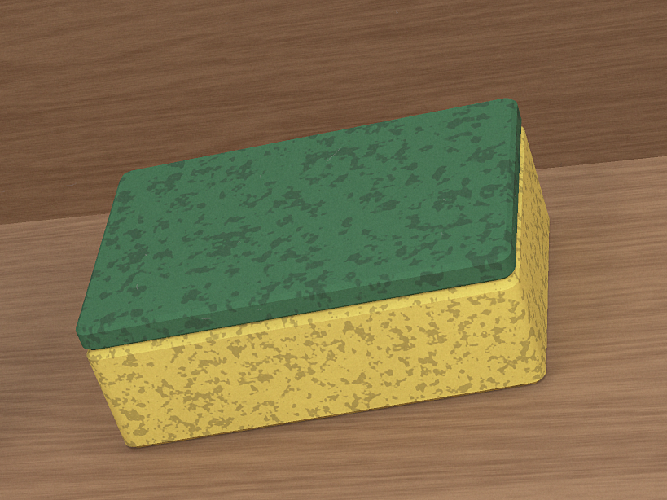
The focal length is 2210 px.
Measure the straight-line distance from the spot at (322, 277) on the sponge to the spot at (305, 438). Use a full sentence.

The distance from the spot at (322, 277) on the sponge to the spot at (305, 438) is 3.8 cm.

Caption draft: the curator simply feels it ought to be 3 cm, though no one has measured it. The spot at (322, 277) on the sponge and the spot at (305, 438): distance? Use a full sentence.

A straight line from the spot at (322, 277) on the sponge to the spot at (305, 438) would be 3.8 cm long.

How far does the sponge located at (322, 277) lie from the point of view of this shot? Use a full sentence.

The z-distance from the camera to the sponge located at (322, 277) is 45.4 cm.

